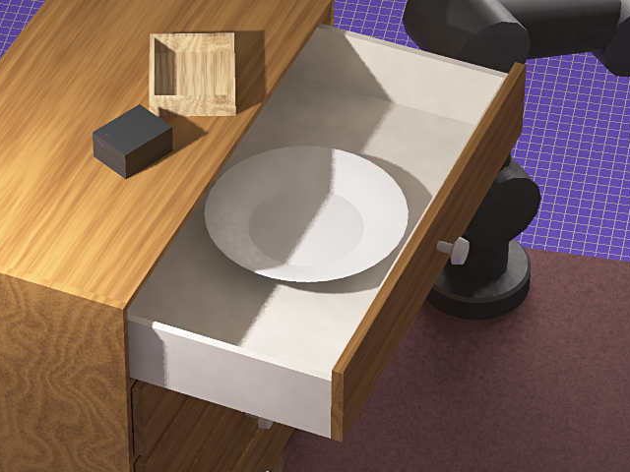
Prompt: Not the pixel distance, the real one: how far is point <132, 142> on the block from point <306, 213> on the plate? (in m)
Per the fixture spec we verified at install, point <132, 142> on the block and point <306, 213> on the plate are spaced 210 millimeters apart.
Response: 0.21 m

